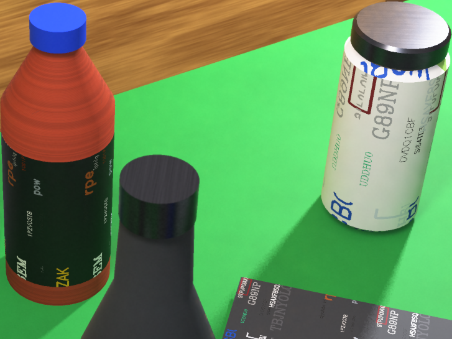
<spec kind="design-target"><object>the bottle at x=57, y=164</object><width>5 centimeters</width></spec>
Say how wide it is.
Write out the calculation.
Depth ≈ 71.0 cm
Edges: (2, 154), (113, 154)
Apparent size = 113 − 2 = 111 px
Focal length ≈ 1280 px
Physical size = depth × apparent size / focal length = 71.0 × 111 / 1280 = 6.2 cm
